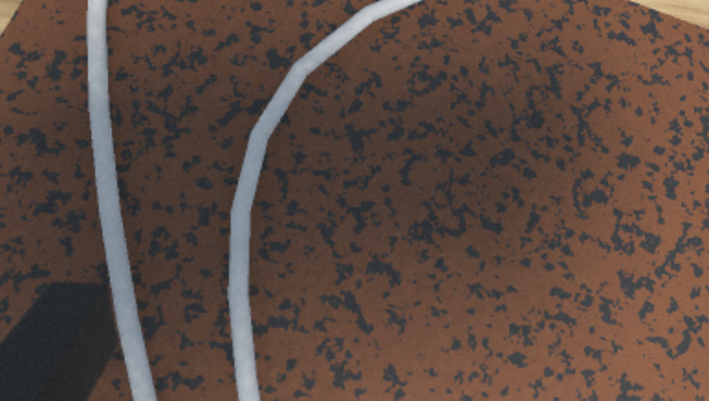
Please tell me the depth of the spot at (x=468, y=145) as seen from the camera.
22.1cm
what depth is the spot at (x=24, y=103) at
21.3cm
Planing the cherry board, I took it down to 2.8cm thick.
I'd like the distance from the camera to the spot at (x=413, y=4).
23.3cm
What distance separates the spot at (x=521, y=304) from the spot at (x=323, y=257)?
5.2cm
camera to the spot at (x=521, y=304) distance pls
20.9cm
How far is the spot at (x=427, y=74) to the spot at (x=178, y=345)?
9.5cm
